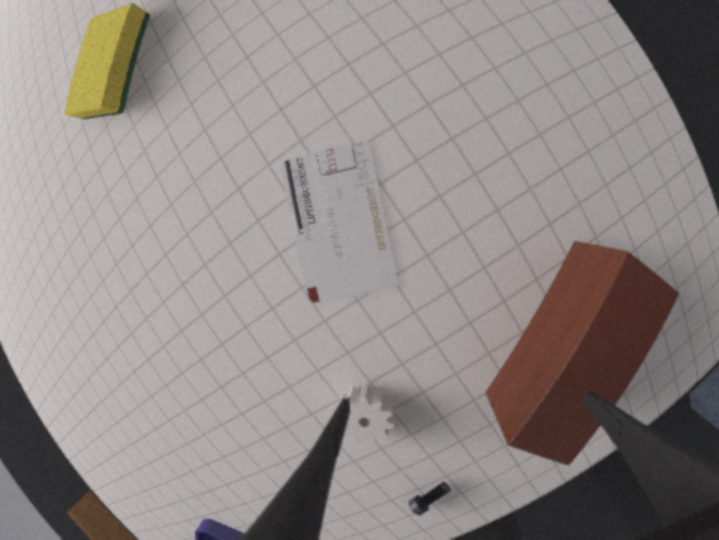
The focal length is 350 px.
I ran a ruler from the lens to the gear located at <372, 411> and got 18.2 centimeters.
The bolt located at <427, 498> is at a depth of 19.8 centimeters.
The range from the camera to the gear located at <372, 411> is 18.2 centimeters.
